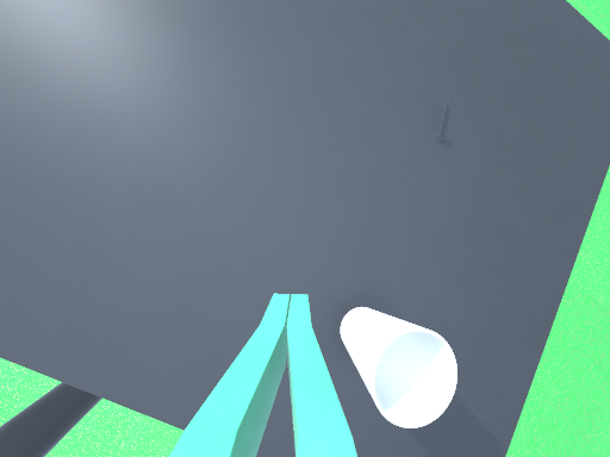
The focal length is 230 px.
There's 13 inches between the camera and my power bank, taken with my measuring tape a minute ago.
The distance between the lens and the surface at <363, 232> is 12 inches.
